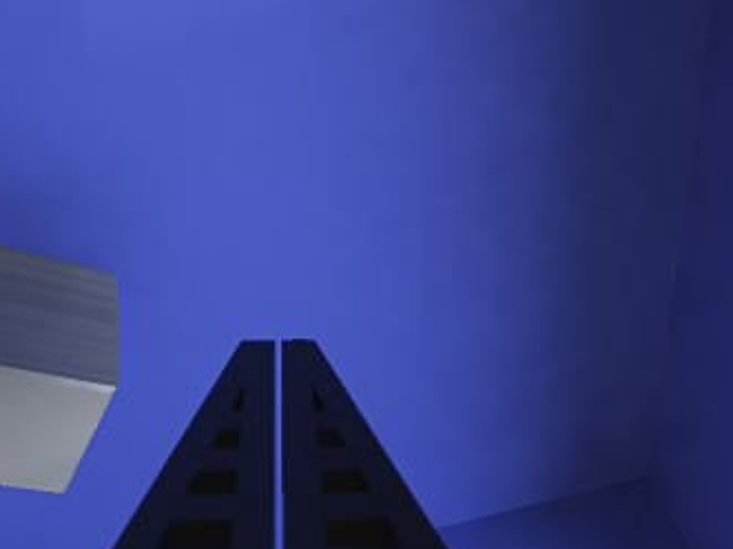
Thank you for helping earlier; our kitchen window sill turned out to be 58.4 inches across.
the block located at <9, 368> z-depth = 5.3 inches.
